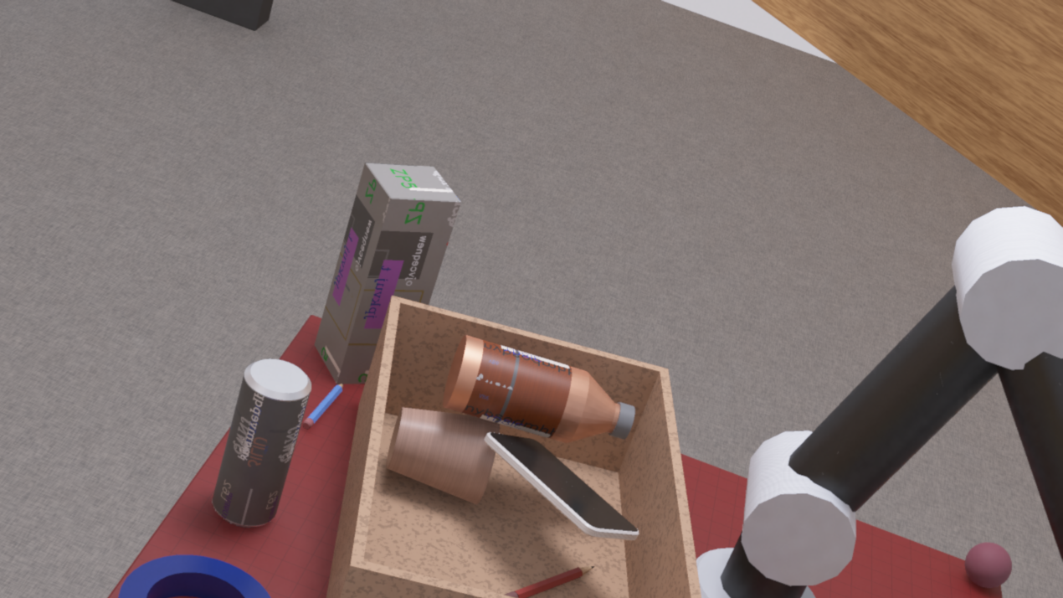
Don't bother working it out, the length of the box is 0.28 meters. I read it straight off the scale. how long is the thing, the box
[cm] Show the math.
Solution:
True span = 28.0 cm (from the question)
There's nothing to calculate: the length is 28.0 cm.
